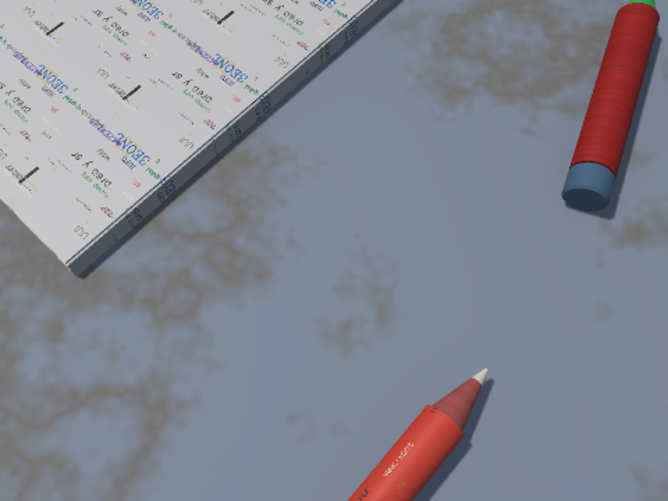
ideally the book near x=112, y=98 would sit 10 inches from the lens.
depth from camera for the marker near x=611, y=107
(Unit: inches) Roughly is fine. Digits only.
10
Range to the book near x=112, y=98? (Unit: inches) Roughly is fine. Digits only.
11
